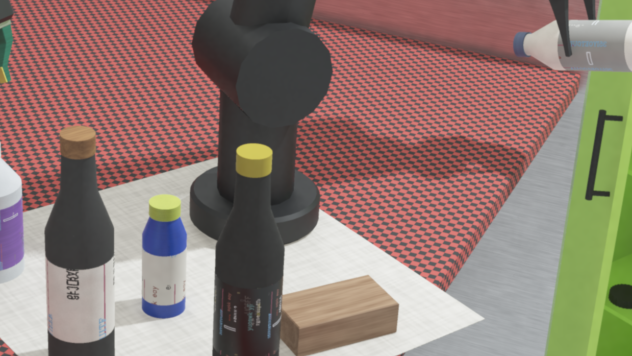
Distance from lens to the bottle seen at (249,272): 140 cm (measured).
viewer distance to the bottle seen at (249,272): 140 cm.
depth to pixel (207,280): 167 cm.
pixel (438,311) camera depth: 164 cm.
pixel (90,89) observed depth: 212 cm.
